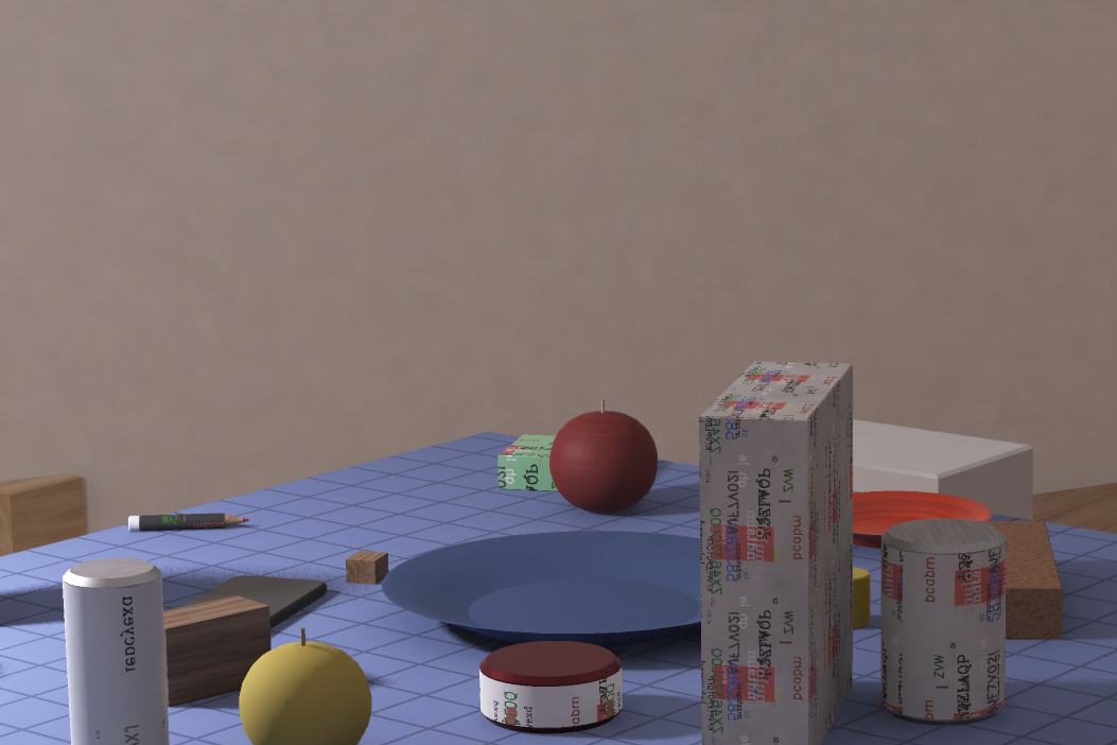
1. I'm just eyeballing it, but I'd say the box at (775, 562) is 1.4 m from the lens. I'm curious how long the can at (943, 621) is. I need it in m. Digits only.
0.12
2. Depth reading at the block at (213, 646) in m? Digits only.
1.95
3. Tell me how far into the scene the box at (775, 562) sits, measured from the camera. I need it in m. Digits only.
1.78
